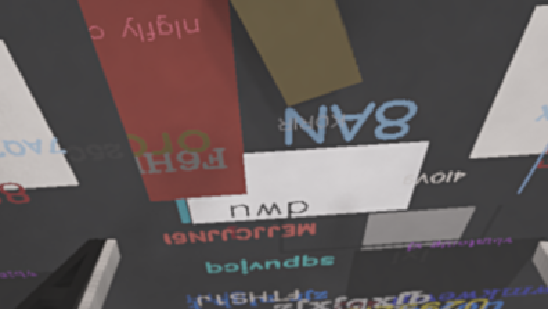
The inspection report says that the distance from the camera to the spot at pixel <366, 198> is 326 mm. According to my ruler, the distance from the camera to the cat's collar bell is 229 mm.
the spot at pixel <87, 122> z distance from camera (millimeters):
251
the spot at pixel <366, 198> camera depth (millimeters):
326
